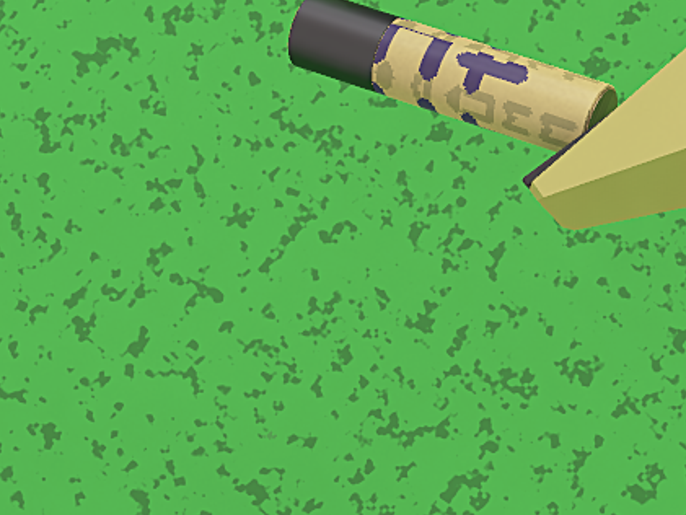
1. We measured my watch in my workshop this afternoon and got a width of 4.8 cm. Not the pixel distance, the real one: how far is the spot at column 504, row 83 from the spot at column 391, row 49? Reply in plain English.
About 1.6 cm.
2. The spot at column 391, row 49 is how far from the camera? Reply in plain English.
Somewhere near 62.4 cm.
